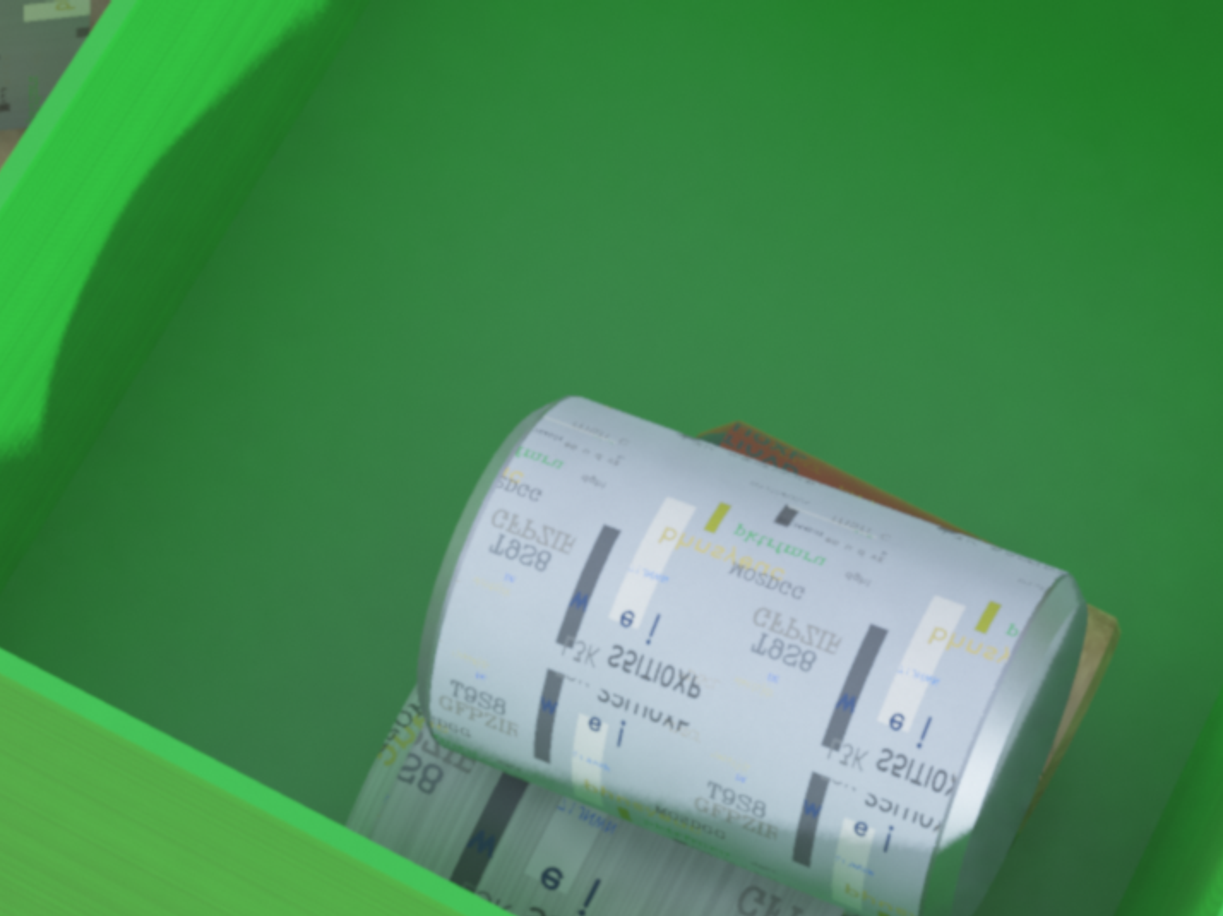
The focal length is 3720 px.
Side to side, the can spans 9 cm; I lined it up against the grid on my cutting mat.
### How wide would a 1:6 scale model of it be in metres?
0.015

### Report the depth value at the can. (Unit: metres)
0.846

